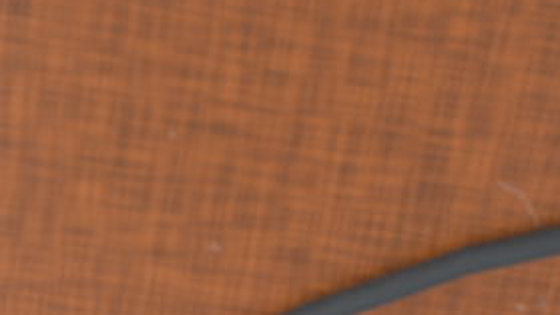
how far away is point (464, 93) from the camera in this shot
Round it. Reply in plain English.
I'd say 20cm.
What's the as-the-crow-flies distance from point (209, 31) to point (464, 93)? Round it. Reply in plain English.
Close to 4cm.
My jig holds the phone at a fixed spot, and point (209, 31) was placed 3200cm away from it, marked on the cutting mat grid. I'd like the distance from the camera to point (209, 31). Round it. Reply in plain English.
I think there's been a mix-up: it looks like 19cm, not 3200cm.
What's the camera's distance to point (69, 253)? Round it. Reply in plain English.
I'd say 20cm.
